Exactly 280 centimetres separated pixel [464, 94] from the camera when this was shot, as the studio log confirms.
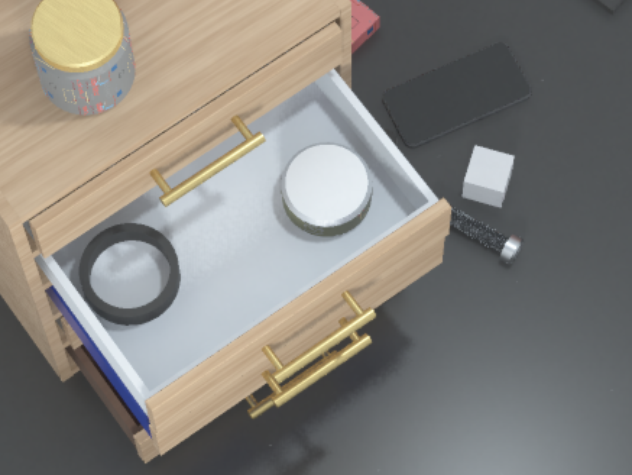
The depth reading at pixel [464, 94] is 280 centimetres.
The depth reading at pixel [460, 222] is 273 centimetres.
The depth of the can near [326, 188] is 241 centimetres.
